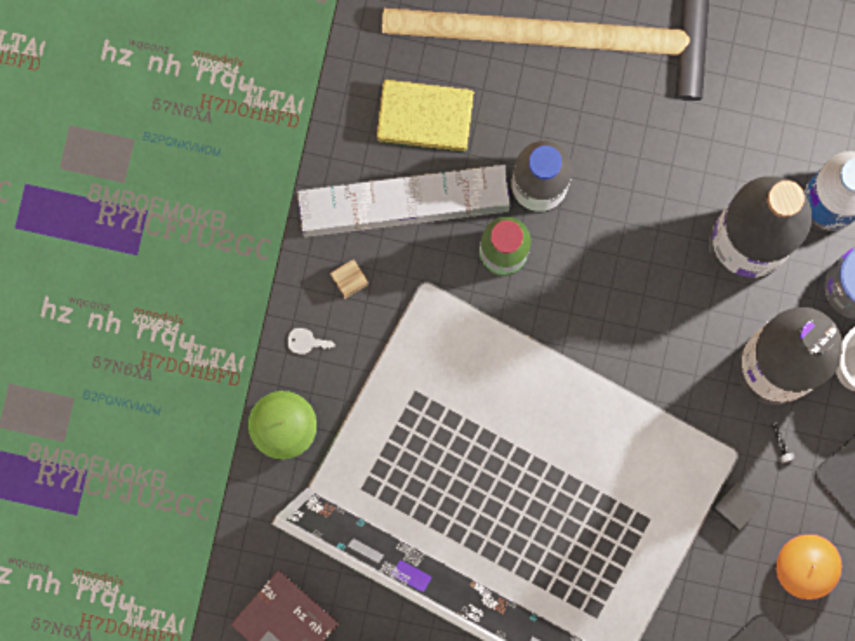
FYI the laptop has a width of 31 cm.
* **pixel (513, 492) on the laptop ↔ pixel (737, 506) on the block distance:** 19 cm
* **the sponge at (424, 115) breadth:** 7 cm
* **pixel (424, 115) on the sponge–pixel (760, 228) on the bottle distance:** 34 cm
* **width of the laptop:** 31 cm
